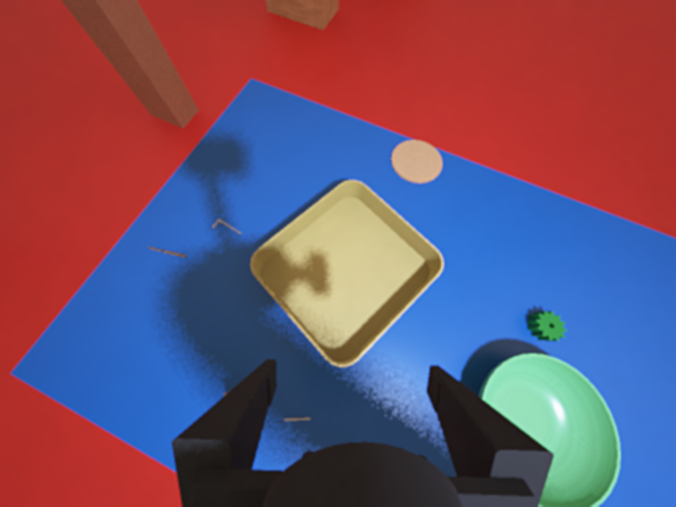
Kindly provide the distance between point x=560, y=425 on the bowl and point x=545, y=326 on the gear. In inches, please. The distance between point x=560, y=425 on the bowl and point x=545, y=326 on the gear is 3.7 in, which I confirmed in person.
3.7
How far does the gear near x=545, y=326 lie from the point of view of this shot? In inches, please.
10.7
